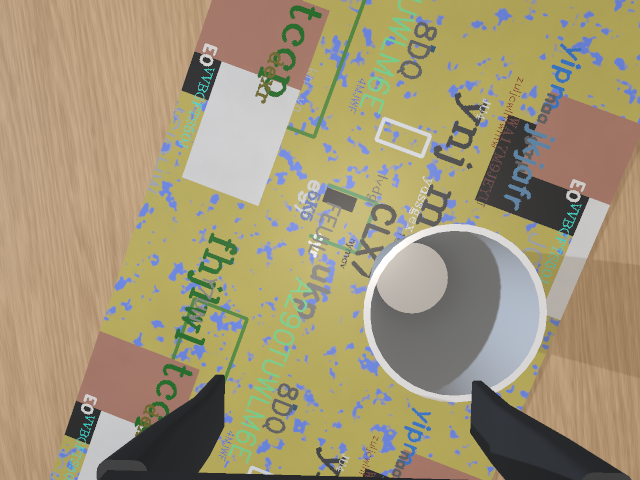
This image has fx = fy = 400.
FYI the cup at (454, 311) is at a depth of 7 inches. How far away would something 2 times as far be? 14 inches
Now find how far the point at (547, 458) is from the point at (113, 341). 8 inches
